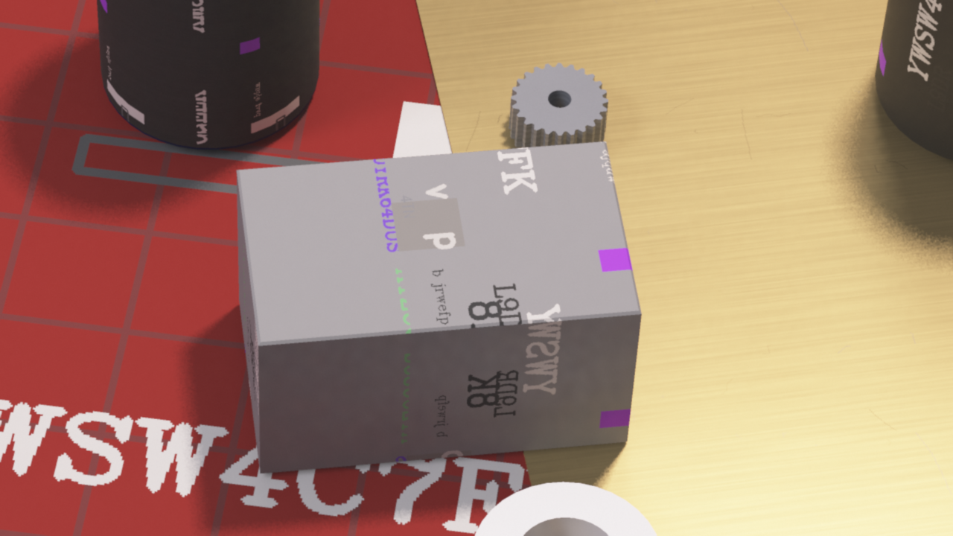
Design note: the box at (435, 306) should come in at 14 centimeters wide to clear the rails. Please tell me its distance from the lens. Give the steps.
Actual size ≈ 12.5 cm
Edge pixels: (242, 322), (636, 288)
Size in the image = √((636 - 242)² + (322 - 288)²) = 395 px
Focal length ≈ 3760 px
Depth = focal length · actual size / size in the image = 3760 · 12.5 / 395 = 119.0 cm
